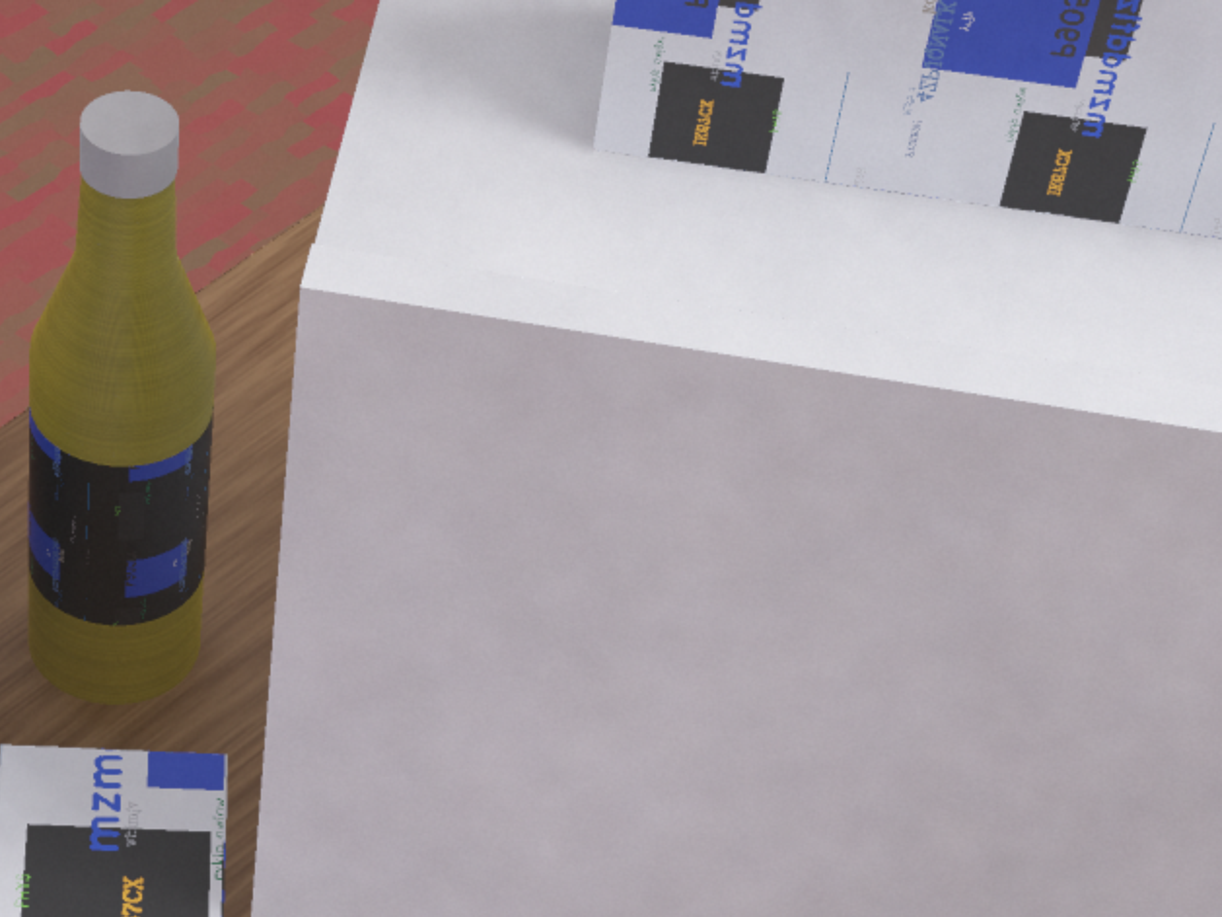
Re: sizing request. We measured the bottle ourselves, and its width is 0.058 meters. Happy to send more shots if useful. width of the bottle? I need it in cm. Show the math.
Physical size = 5.8 cm (from the question)
So the width is 5.8 cm.
